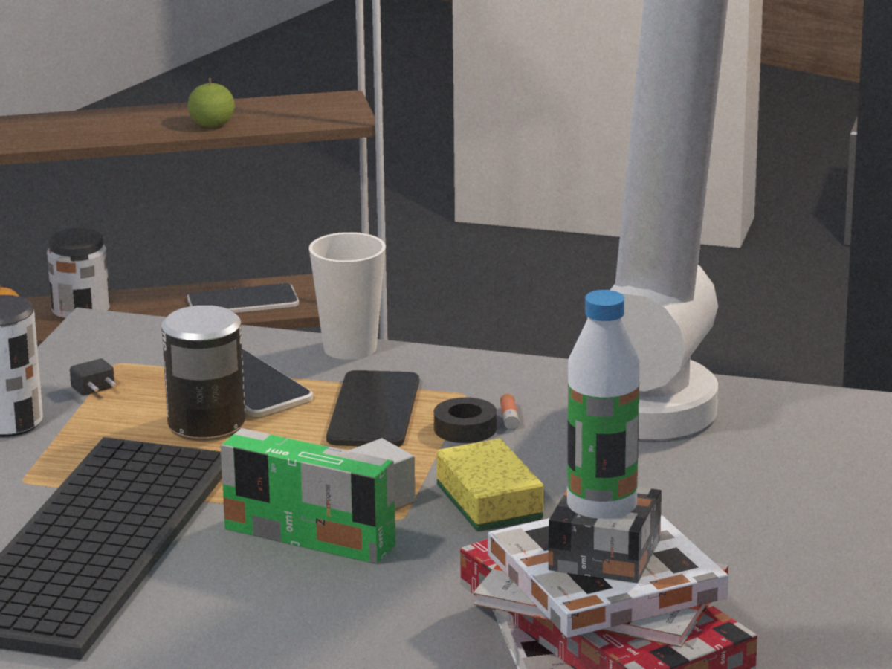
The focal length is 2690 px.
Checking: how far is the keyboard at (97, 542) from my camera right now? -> The depth is 233 cm.
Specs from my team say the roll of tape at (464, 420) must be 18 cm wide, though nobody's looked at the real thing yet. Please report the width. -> I'd put it at 6 cm.
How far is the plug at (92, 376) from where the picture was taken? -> 263 cm.
